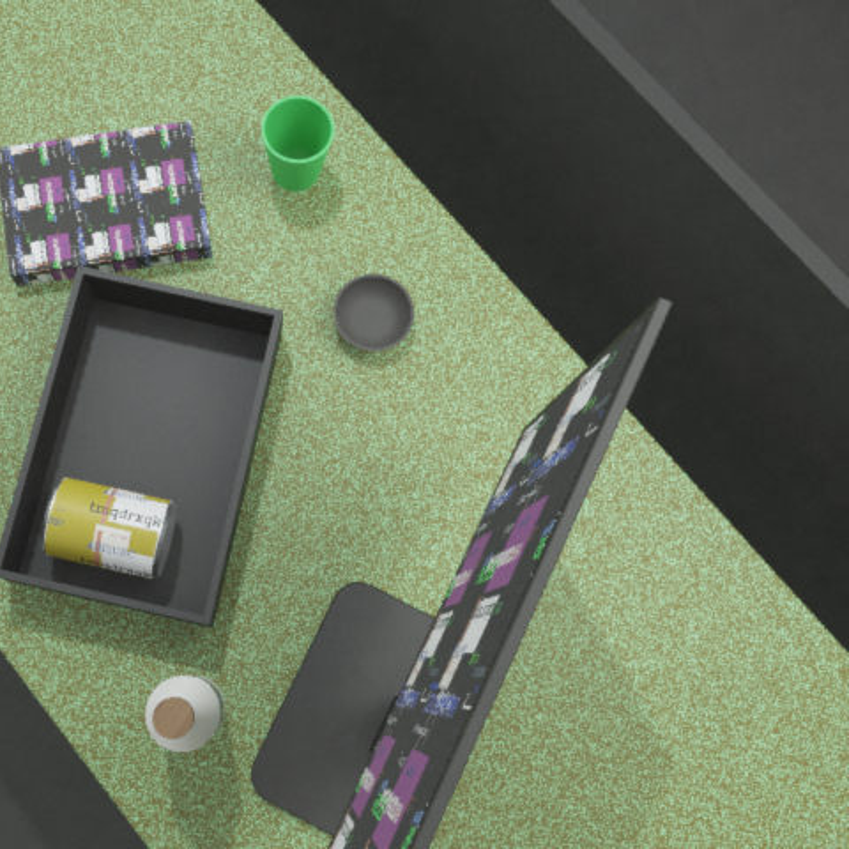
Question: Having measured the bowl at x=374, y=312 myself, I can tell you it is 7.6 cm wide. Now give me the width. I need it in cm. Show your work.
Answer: Real size ≈ 7.6 cm, as given
No estimate is needed, so the answer is 7.6 cm.
